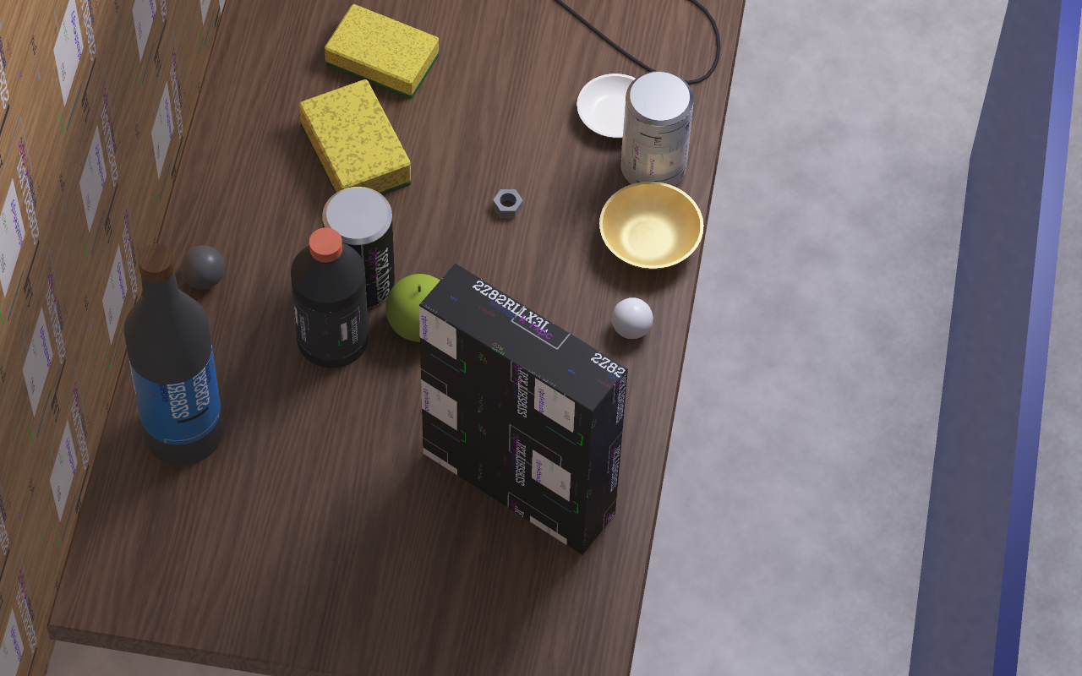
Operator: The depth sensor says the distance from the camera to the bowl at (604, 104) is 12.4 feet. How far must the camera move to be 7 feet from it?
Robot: It works out to 5.4 feet.
